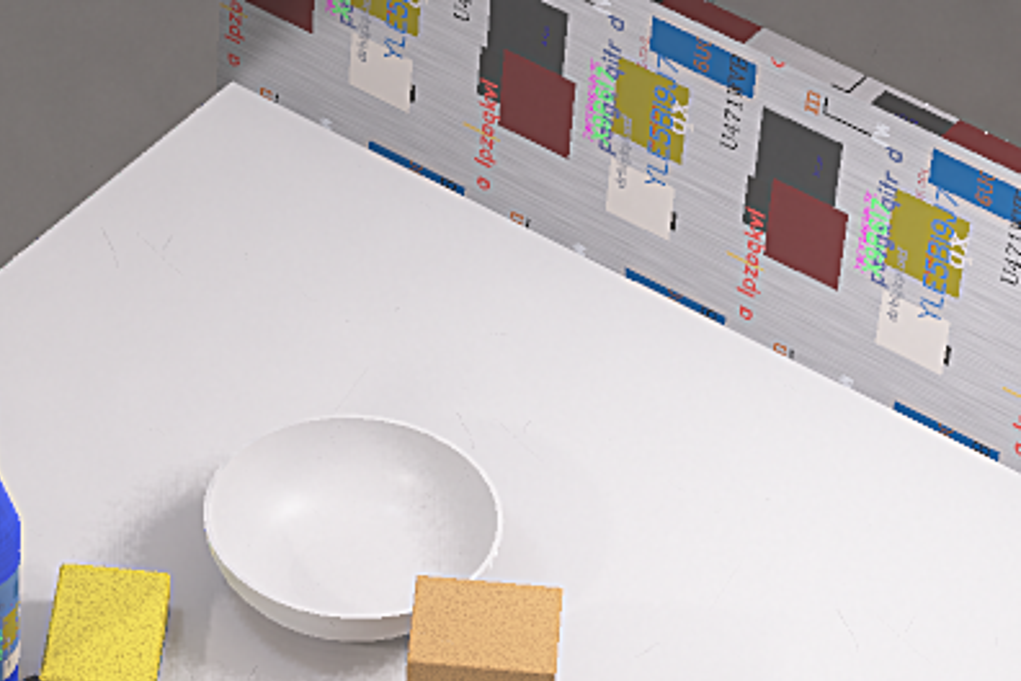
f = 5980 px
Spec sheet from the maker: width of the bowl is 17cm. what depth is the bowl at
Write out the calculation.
Real size = 17.0 cm, as given
Endpoints: (204, 528), (501, 528)
Size in the image = 501 - 204 = 297 px
Depth = focal length * real size / size in the image = 5980 * 17.0 / 297 = 342.3 cm
